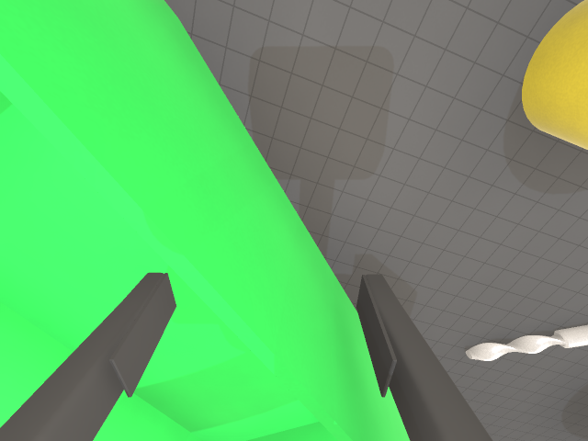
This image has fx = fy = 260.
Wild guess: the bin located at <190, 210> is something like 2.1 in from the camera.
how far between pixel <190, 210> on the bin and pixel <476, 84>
approx 4.4 in

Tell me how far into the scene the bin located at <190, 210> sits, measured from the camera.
It's 1.9 in away.

